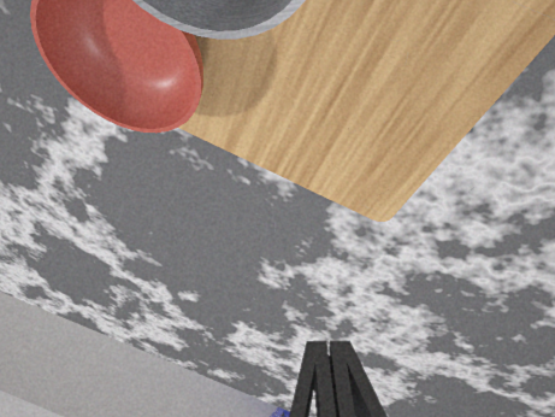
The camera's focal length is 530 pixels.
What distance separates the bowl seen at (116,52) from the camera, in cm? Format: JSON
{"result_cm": 30.9}
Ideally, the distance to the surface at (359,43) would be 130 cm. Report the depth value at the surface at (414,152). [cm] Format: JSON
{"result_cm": 30}
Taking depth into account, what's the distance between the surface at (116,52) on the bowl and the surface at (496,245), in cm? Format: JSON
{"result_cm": 26.2}
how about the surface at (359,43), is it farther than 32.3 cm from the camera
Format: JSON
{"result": false}
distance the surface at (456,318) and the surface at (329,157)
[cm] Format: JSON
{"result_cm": 18}
